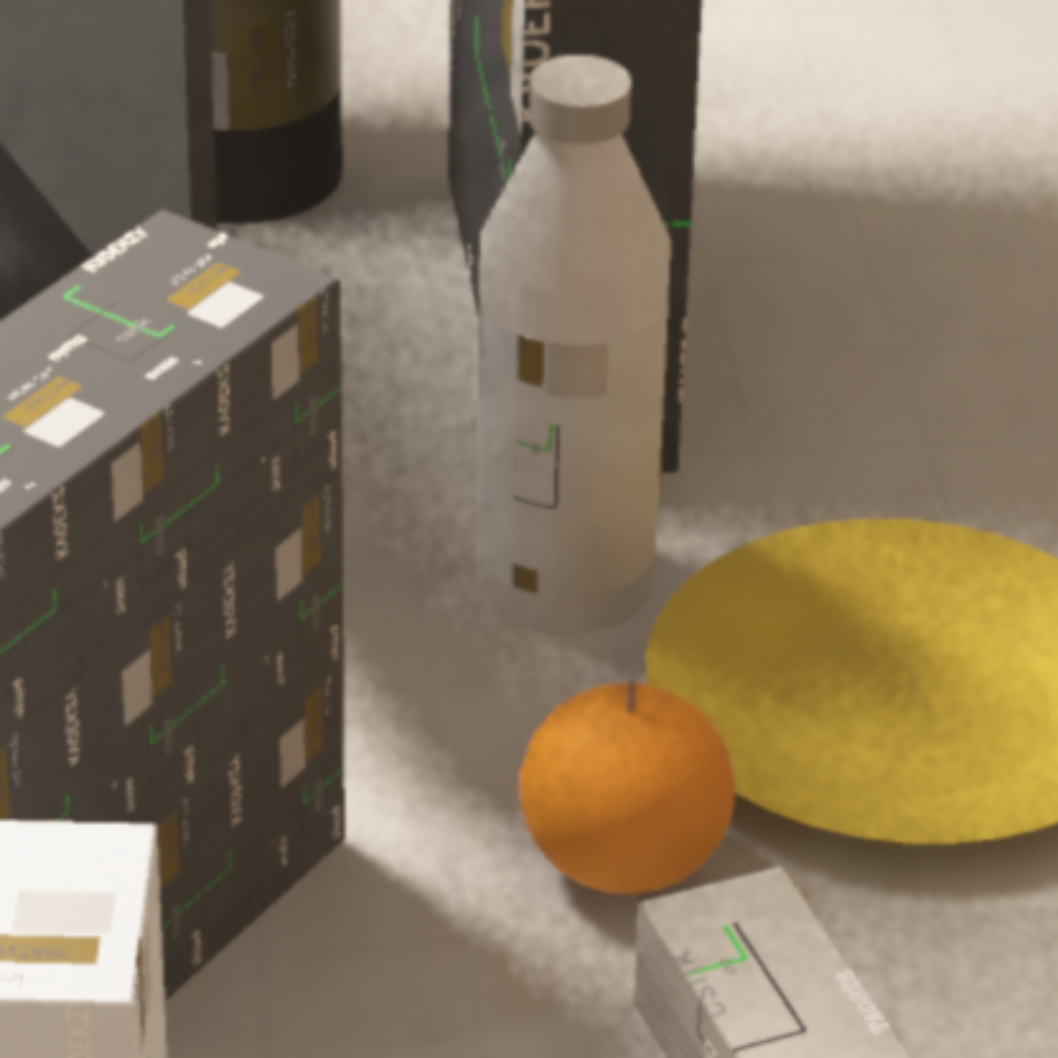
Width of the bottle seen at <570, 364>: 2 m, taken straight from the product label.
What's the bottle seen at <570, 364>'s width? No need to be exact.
It looks closer to 2 inches, so I'd double-check that 2 m.

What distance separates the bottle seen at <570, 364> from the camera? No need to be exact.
About 49 inches

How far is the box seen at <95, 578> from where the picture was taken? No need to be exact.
About 42 inches

